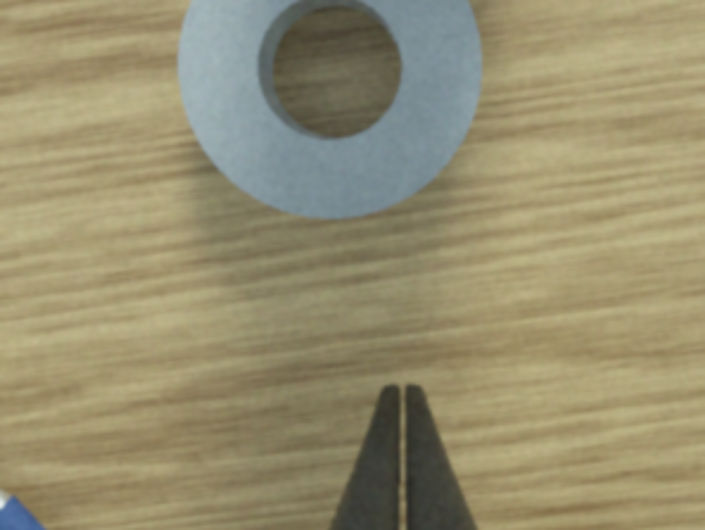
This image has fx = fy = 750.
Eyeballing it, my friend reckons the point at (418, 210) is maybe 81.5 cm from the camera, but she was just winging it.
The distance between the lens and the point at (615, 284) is 18.5 cm.
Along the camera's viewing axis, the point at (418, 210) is 18.5 cm out.
